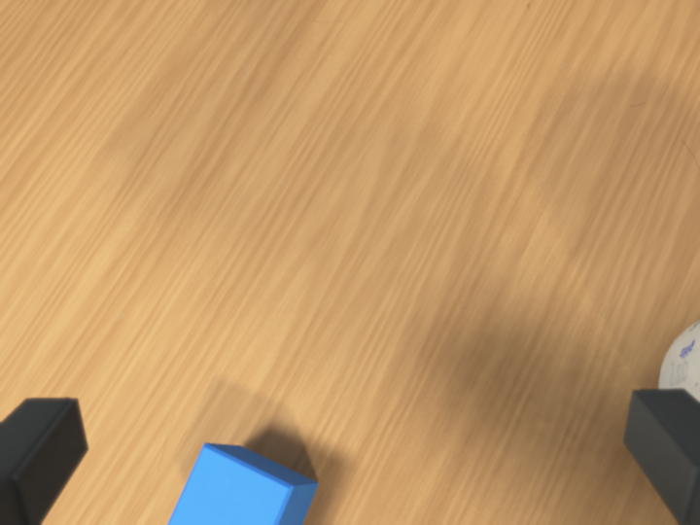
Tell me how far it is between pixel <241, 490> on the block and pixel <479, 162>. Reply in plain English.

From pixel <241, 490> on the block to pixel <479, 162> it is 164 mm.

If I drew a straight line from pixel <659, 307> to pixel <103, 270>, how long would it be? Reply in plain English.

The Euclidean distance from pixel <659, 307> to pixel <103, 270> measures 241 mm.

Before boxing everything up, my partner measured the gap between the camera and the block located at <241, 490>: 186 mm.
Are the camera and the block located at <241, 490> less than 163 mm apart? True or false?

false

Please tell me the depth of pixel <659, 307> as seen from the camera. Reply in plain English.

The depth at pixel <659, 307> is 211 mm.

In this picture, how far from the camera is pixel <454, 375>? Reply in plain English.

The z-distance from the camera to pixel <454, 375> is 217 mm.

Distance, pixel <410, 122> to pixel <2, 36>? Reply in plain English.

The direct distance between pixel <410, 122> and pixel <2, 36> works out to 238 mm.

